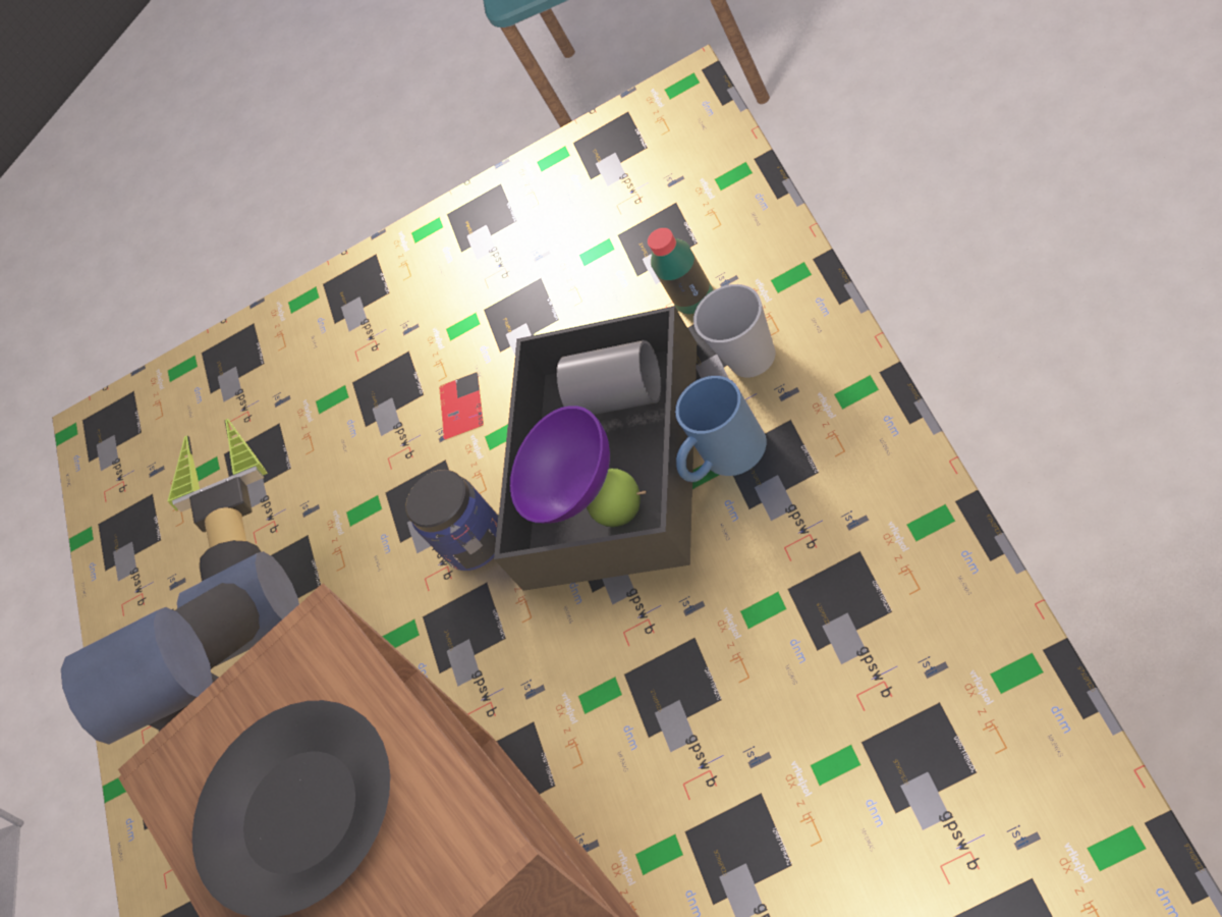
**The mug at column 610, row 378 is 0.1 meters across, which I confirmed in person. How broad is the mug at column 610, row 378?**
0.1 meters, as you mentioned.

